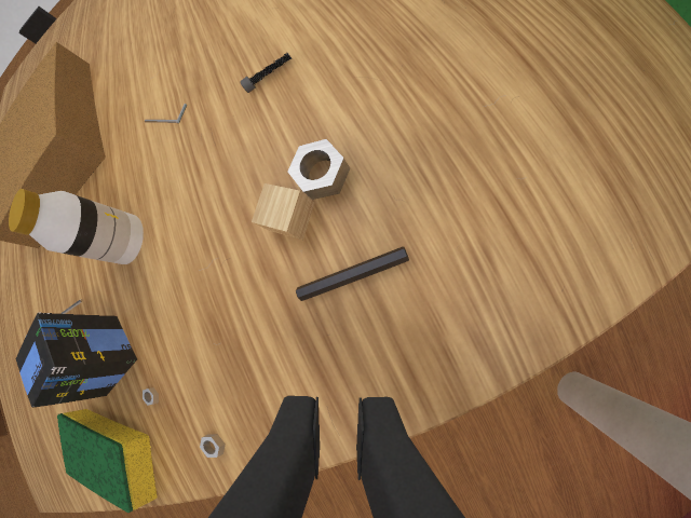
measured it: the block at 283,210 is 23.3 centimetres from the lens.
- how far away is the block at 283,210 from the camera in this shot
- 23.3 centimetres.
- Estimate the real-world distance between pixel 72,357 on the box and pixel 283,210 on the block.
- Roughly 21.2 centimetres.
